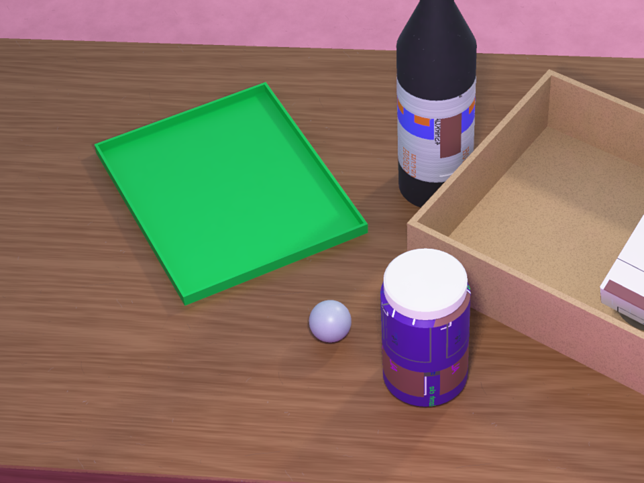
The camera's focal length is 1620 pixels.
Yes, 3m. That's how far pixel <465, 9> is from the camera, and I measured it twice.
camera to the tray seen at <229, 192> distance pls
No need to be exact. 1.7m
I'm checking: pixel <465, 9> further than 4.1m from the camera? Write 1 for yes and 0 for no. 0
